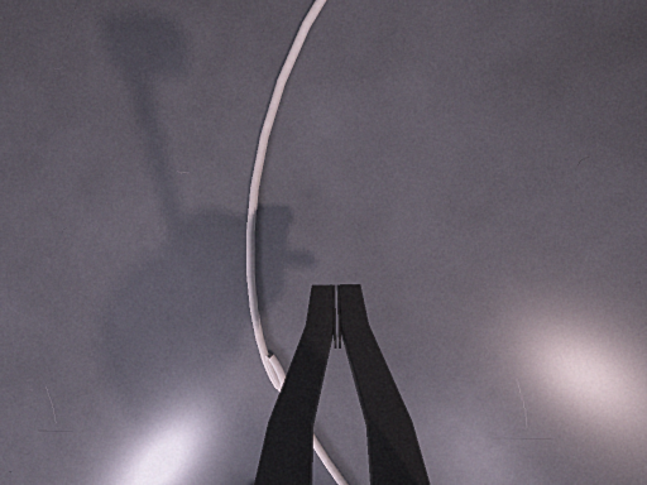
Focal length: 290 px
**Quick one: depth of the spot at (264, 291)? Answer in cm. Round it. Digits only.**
22

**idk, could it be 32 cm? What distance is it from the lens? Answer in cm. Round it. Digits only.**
22

